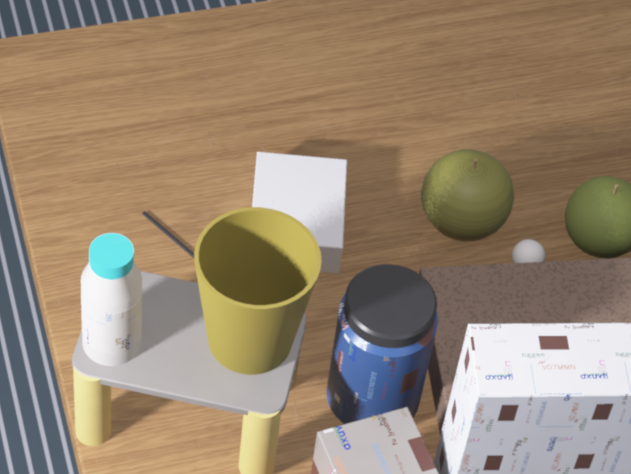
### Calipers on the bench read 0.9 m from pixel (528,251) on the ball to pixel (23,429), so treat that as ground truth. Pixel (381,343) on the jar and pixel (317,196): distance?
Around 0.21 m.

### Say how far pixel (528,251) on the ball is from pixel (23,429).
0.9 m.

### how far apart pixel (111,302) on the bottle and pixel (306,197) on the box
Around 0.27 m.

